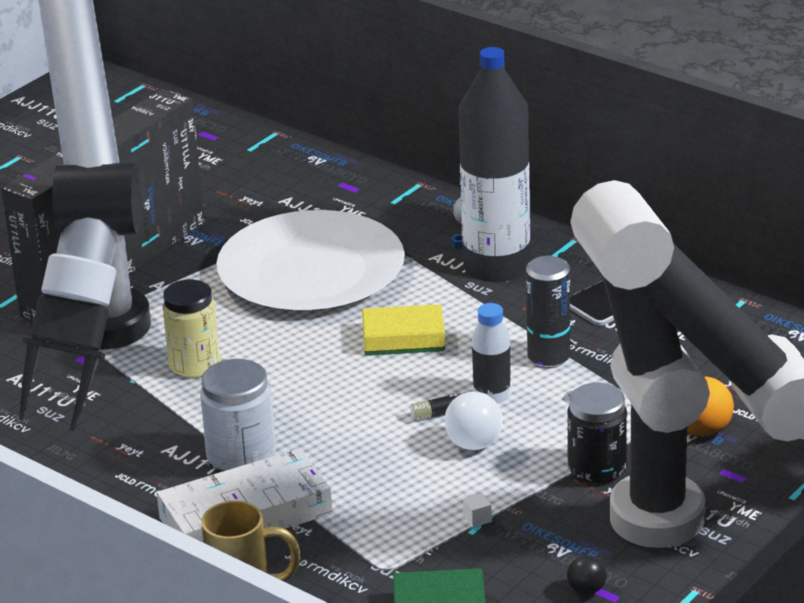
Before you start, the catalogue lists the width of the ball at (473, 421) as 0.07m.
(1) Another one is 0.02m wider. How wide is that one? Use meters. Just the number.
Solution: 0.09
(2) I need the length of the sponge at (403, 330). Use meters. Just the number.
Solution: 0.1
